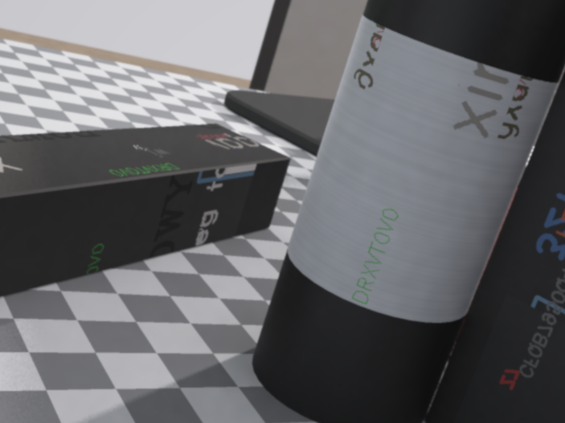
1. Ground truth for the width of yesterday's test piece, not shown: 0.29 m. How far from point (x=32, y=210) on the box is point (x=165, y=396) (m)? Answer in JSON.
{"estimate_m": 0.072}
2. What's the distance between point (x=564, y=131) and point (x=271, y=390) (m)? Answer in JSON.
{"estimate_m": 0.117}
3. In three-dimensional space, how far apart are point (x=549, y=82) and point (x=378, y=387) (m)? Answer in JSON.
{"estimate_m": 0.1}
